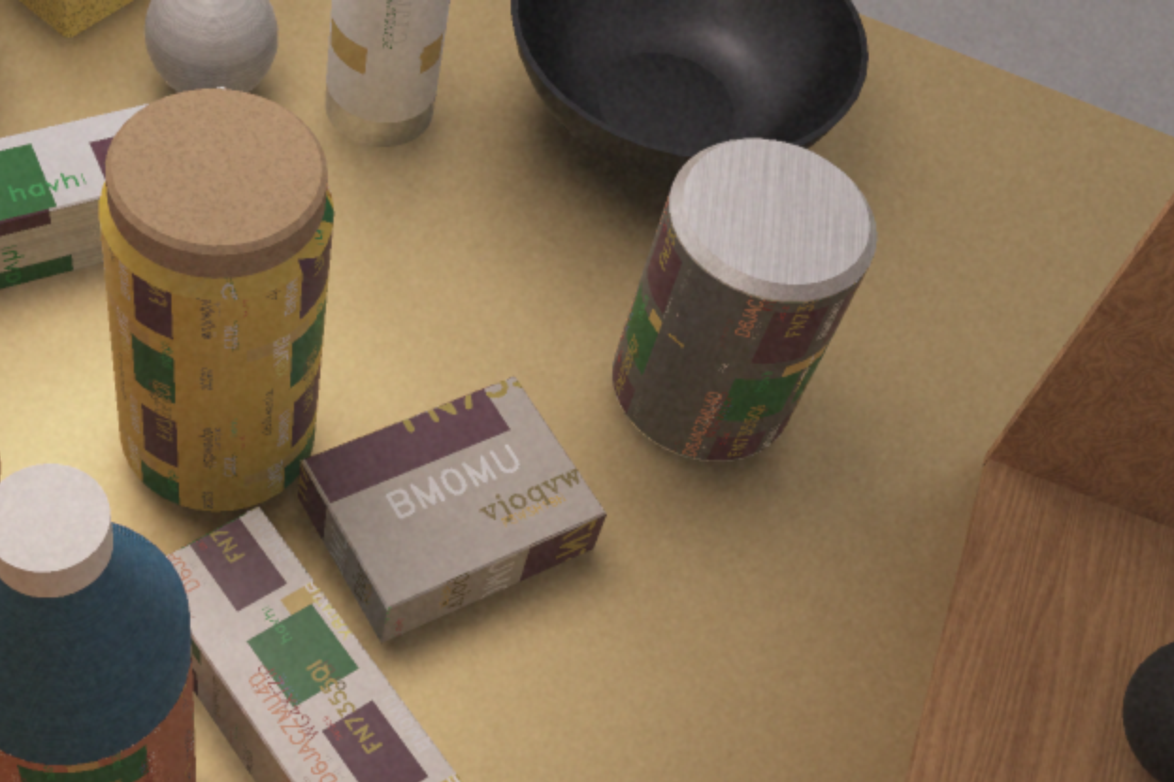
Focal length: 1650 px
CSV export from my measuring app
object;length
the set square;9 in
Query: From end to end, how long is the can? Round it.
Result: 5 in.
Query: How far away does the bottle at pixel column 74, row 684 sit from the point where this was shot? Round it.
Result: 16 in.
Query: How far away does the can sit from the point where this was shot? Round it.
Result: 22 in.
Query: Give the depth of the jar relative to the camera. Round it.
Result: 20 in.
